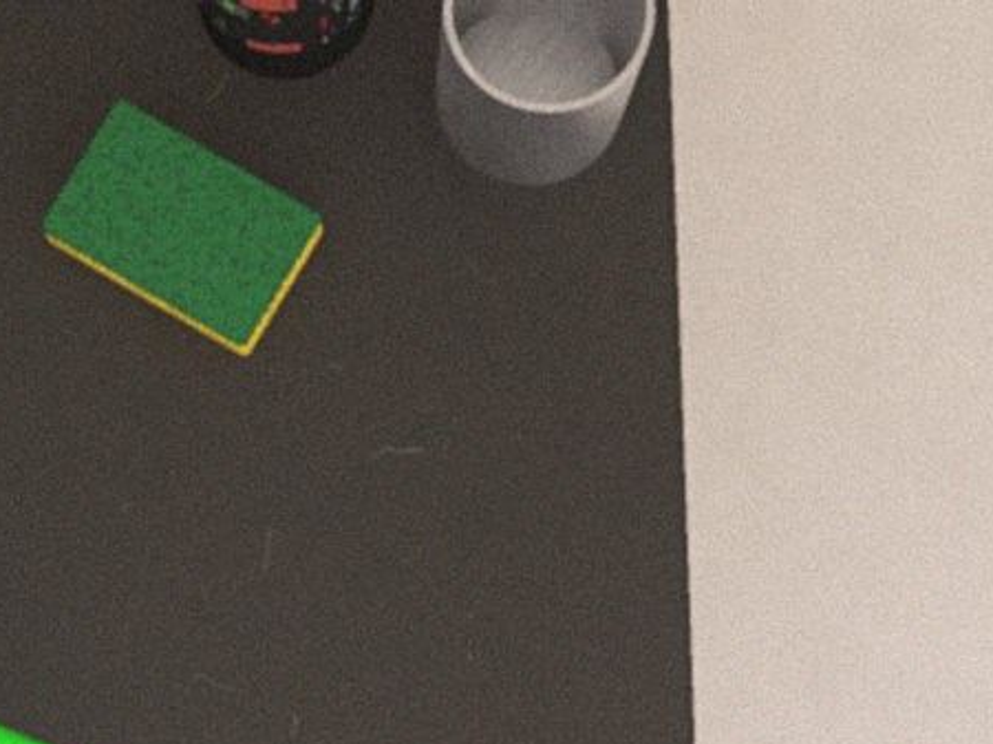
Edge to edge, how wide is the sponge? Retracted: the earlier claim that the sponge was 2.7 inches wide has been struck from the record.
2.6 inches.
